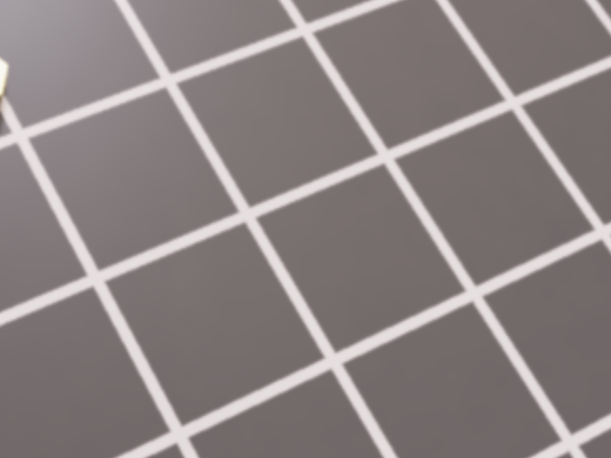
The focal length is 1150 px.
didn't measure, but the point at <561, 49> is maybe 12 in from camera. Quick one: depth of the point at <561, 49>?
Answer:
It's 11.8 in away.
